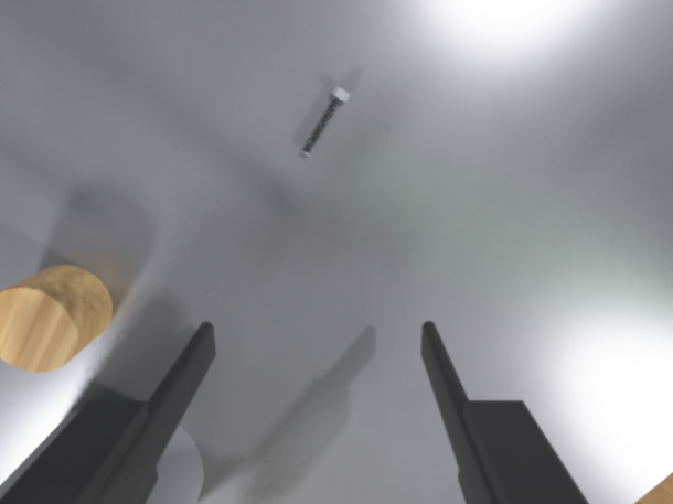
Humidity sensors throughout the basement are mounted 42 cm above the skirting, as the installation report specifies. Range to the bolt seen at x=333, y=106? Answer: Relative to the camera, the bolt seen at x=333, y=106 sits at a depth of 18.9 cm.
